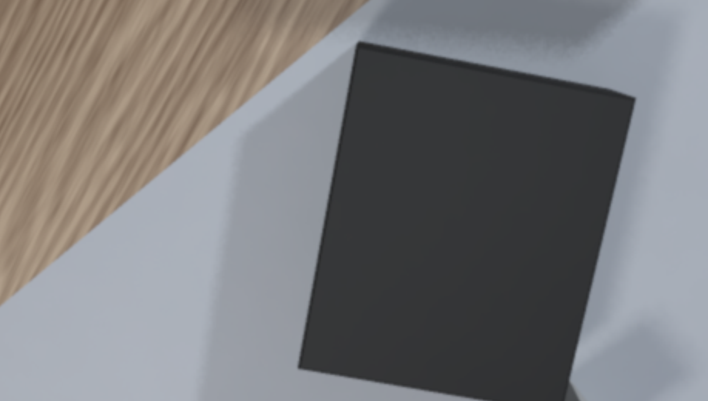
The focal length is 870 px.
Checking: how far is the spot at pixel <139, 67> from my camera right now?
23.6 cm

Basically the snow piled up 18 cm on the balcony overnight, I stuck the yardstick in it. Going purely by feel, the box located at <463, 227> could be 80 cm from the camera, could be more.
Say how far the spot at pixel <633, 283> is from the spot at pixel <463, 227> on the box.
6.2 cm

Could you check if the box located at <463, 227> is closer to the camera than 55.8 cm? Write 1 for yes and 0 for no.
1

